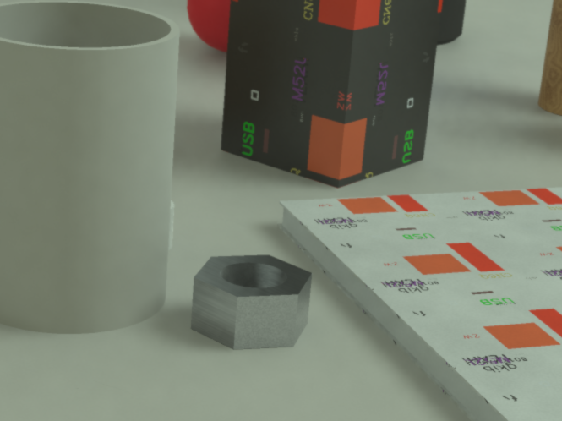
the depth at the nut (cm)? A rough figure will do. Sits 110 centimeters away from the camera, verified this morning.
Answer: 110
